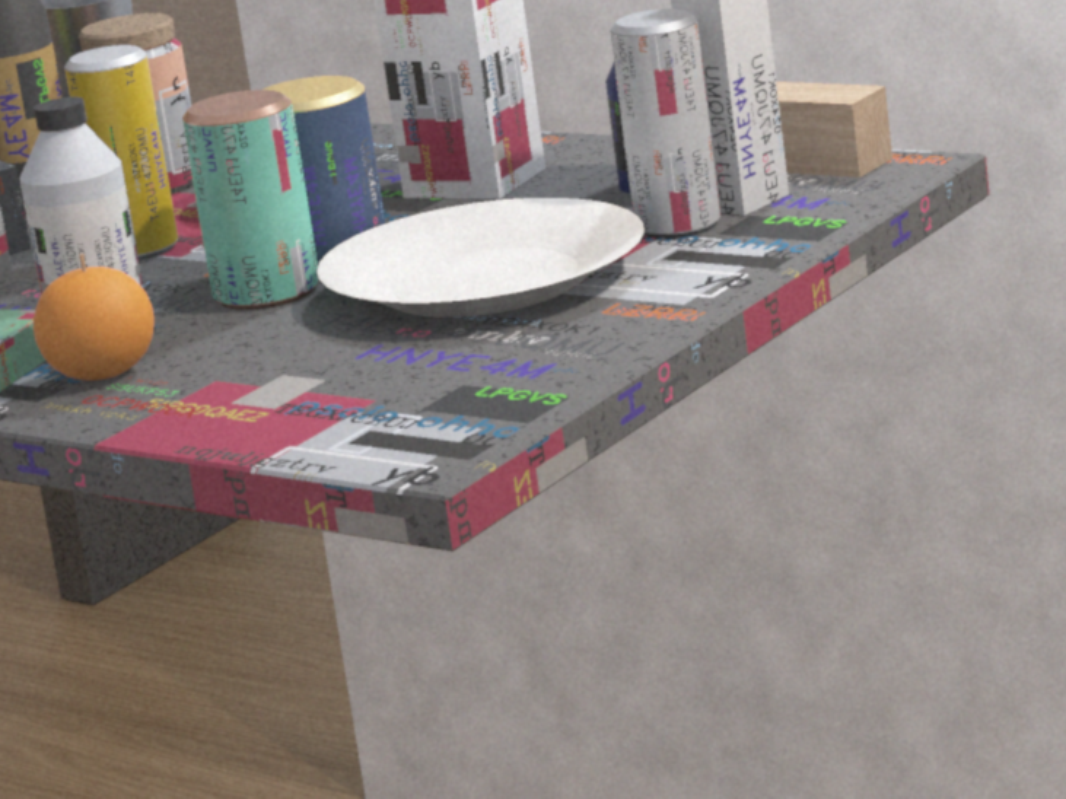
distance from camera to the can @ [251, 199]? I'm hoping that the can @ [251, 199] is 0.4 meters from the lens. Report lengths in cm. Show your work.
Real span ≈ 6.4 cm
Opposite edges: (199, 208), (305, 191)
Apparent span = √((305 − 199)² + (208 − 191)²) = 107 px
Focal length ≈ 2880 px
Depth = focal length × real span ÷ apparent span = 2880 × 6.4 ÷ 107 = 172.3 cm
